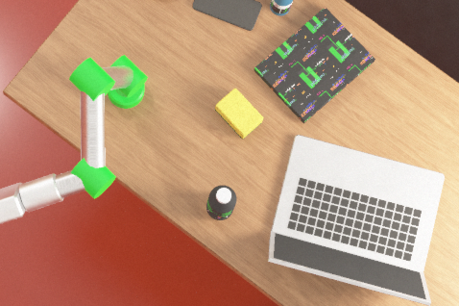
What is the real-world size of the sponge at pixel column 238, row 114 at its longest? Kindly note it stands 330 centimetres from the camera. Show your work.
Distance ~ 330.0 cm (as stated)
Edges: (223, 97), (253, 129)
Size in the image = sqrt((253 - 223)**2 + (129 - 97)**2) = 44 px
Focal length ~ 1580 px
Real size = distance * size in the image / focal length = 330.0 * 44 / 1580 = 9.2 cm
